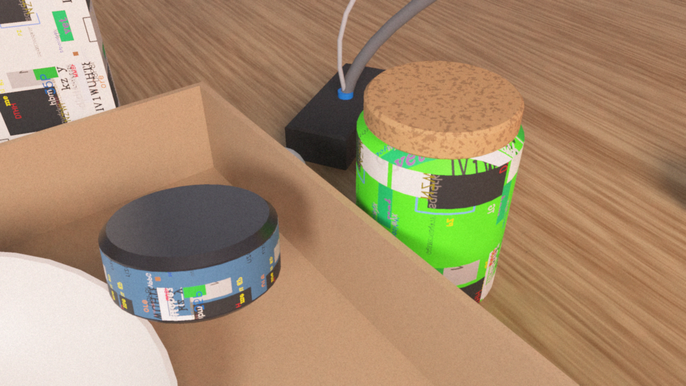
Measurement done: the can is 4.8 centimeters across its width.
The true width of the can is 4.8 centimeters.
